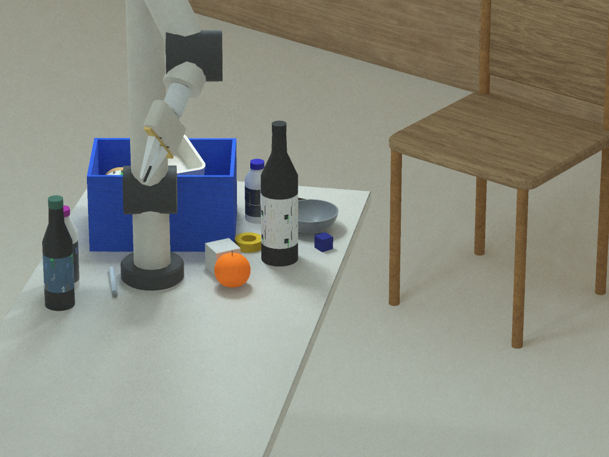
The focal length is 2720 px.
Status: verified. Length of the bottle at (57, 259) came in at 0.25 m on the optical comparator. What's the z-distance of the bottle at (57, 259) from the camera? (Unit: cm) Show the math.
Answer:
True size = 25.0 cm (your figure)
Edges: (55, 195), (60, 310)
Apparent size = √((60 − 55)² + (310 − 195)²) = 115 px
Depth = focal length × true size / apparent size = 2720 × 25.0 / 115 = 591.3 cm
